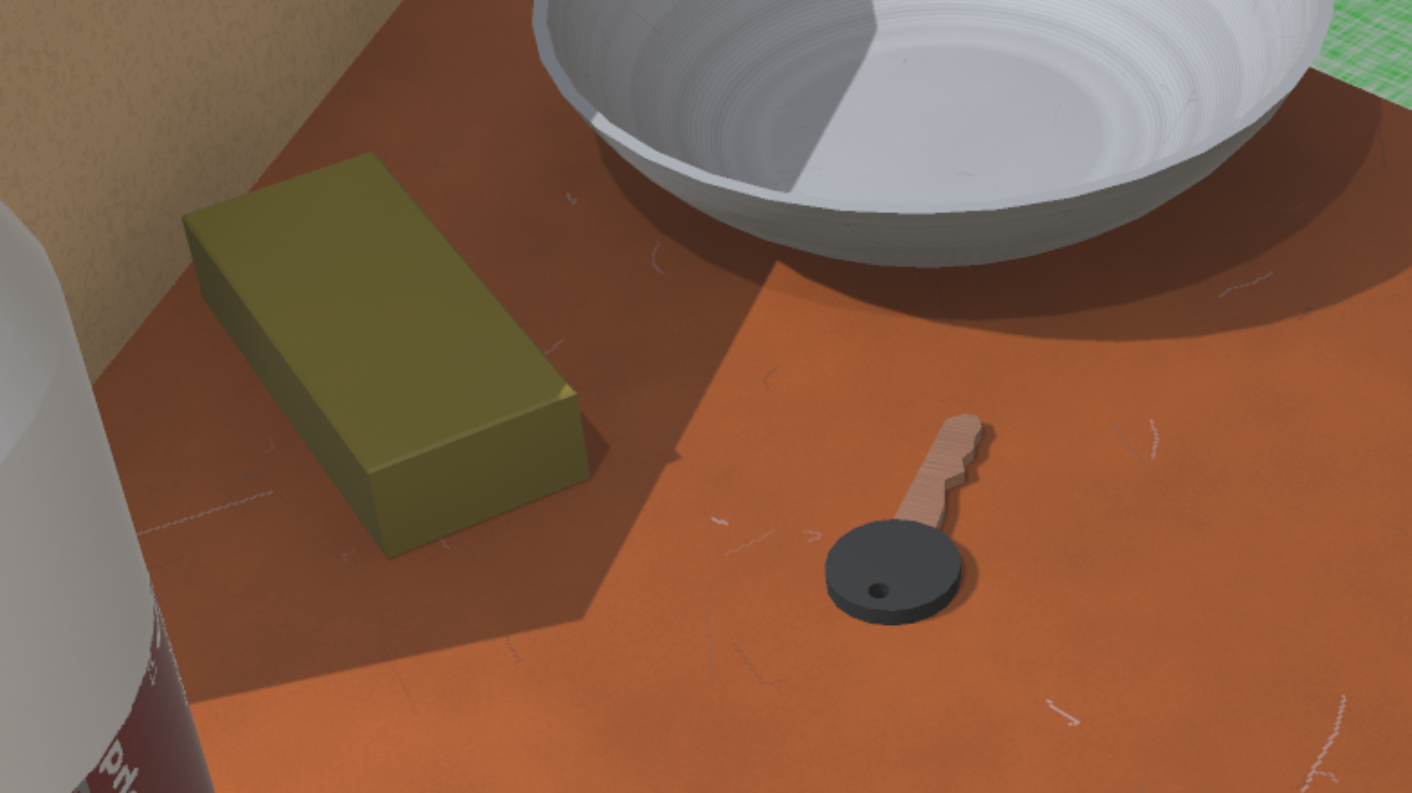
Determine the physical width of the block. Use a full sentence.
The width across the block works out to 4.5 centimeters.
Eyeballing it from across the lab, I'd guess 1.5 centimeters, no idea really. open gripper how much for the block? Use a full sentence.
The width of the block is 4.5 centimeters.
